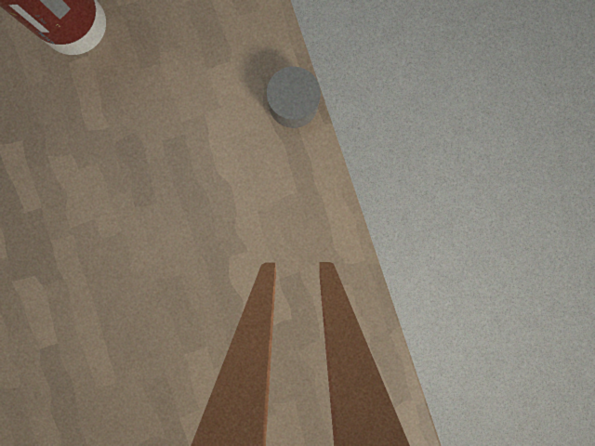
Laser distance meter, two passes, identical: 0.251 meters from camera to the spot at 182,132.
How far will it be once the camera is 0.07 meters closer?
0.181 meters

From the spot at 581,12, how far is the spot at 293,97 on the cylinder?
roughly 1.371 meters

